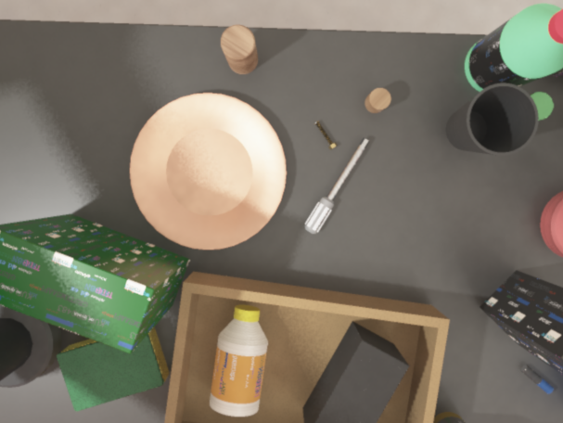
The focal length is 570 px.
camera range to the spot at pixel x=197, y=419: 712 millimetres
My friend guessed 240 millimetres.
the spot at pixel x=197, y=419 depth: 712 millimetres
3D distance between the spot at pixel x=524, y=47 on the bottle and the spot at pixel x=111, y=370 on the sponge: 571 millimetres
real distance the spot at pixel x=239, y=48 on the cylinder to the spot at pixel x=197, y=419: 453 millimetres
